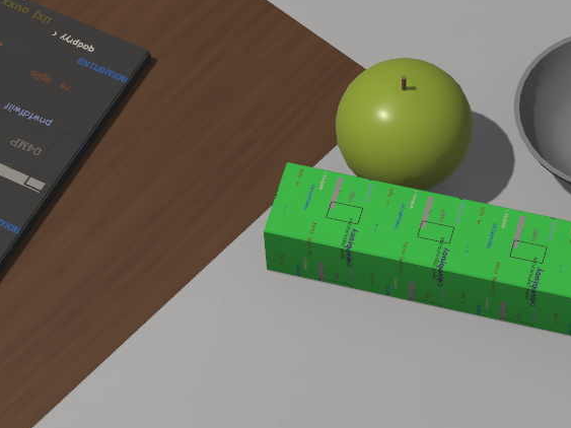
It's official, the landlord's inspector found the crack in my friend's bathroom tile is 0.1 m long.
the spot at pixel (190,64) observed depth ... 1.5 m
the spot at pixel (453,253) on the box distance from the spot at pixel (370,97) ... 0.1 m
